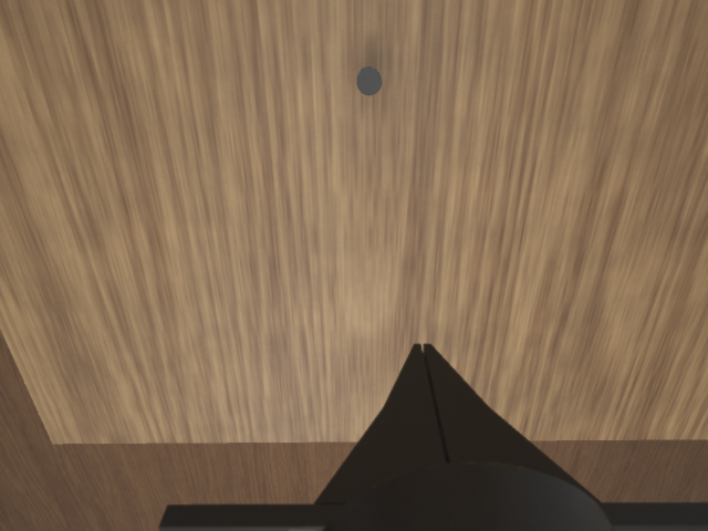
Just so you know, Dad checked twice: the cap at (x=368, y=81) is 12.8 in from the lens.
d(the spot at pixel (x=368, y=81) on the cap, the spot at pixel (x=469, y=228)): 6 in
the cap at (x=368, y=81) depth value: 12.8 in
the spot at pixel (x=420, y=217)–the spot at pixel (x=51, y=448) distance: 85.6 in
